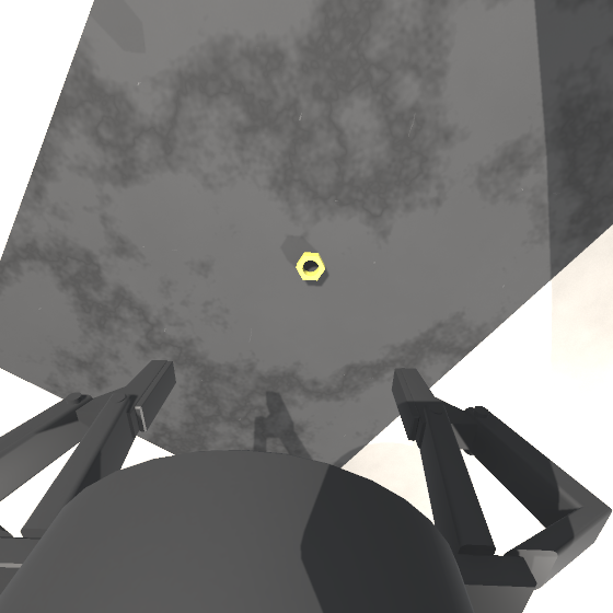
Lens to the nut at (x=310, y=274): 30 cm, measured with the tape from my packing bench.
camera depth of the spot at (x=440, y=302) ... 31.5 cm
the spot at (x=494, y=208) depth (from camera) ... 27.9 cm
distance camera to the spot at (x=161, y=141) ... 26.4 cm
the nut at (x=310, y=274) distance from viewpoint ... 30 cm
